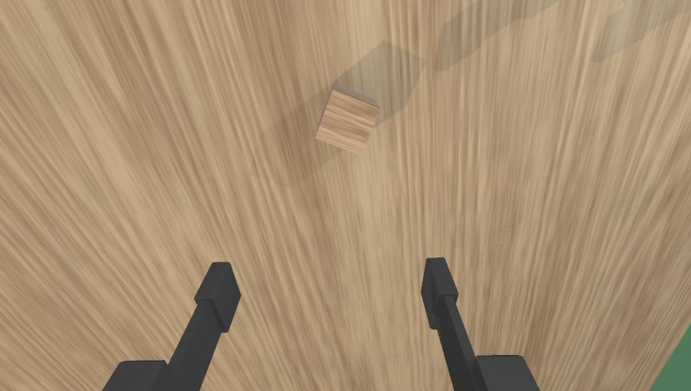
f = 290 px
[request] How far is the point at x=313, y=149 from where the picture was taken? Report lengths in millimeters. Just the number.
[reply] 219
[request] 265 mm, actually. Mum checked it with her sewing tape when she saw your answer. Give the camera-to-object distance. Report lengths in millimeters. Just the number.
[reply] 265
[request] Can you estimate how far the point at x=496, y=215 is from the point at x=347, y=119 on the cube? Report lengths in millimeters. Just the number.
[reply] 194
